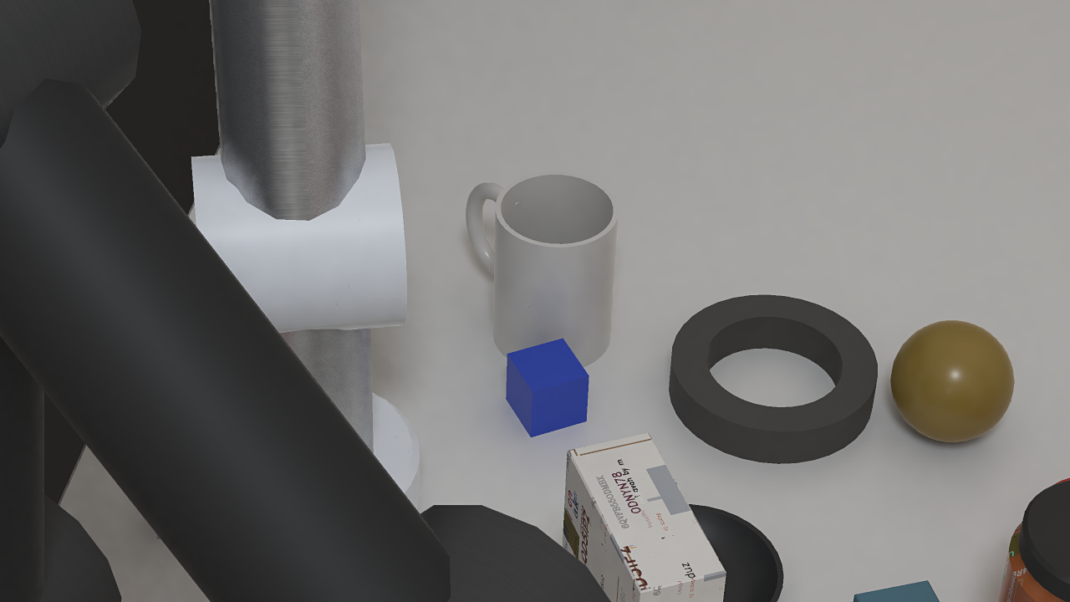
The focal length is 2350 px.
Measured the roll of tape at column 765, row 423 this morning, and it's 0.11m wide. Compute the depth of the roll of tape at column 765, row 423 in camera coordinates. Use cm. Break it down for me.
Real size = 11.0 cm (given)
Edges: (670, 367), (874, 390)
Size in pixels = sqrt((874 - 670)**2 + (390 - 367)**2) = 205 px
Distance from the camera = focal length * real size / size in pixels = 2350 * 11.0 / 205 = 126.1 cm
